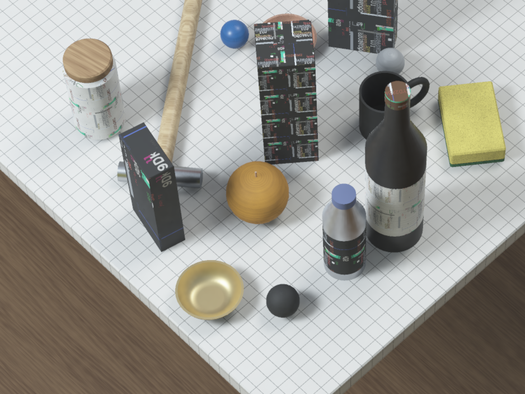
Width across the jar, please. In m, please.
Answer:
approximately 0.07 m
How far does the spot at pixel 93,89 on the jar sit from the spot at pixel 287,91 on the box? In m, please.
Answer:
approximately 0.26 m
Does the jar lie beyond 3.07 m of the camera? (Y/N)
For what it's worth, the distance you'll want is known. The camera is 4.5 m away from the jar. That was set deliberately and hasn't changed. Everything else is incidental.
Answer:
Y
